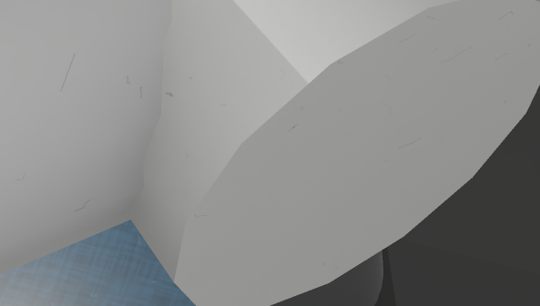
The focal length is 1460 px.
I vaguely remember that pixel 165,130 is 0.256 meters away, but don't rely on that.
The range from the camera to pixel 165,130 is 0.244 meters.
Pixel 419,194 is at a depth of 0.294 meters.
